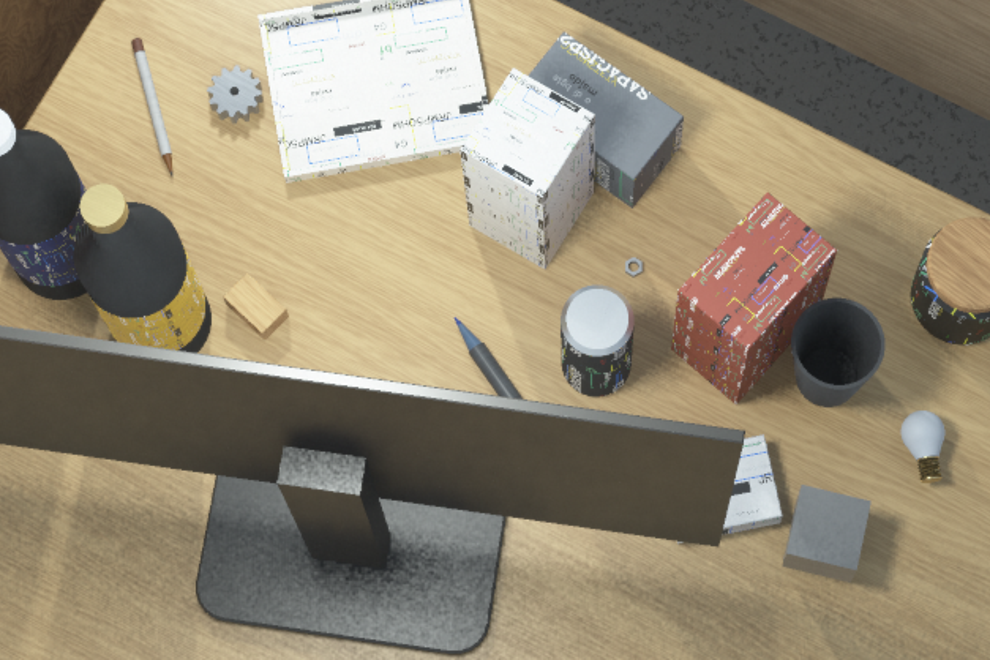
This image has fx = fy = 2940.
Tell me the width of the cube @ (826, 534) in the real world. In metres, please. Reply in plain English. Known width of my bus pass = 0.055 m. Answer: The span of the cube @ (826, 534) from edge to edge is 0.05 m.
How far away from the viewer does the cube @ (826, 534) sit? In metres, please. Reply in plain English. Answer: The camera sees the cube @ (826, 534) at a depth of 2.14 m.
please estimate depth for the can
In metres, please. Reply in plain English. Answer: The can is at a depth of 2.11 m.
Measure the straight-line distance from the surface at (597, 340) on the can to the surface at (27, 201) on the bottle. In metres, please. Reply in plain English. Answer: A straight line from the surface at (597, 340) on the can to the surface at (27, 201) on the bottle would be 0.42 m long.
